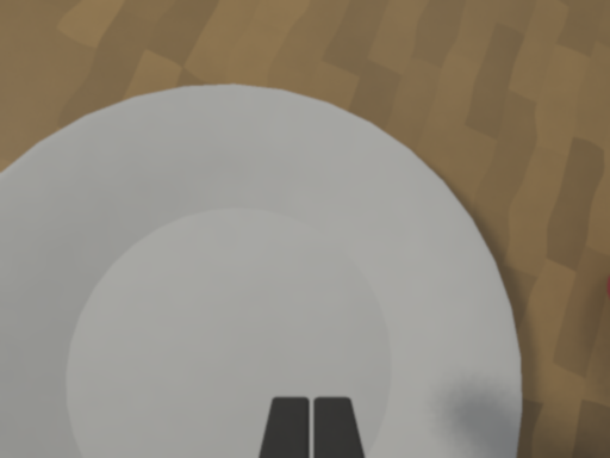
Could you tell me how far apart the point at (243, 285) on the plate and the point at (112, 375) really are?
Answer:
6.1 centimetres
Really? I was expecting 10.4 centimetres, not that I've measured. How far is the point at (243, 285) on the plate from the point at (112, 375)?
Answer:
6.1 centimetres
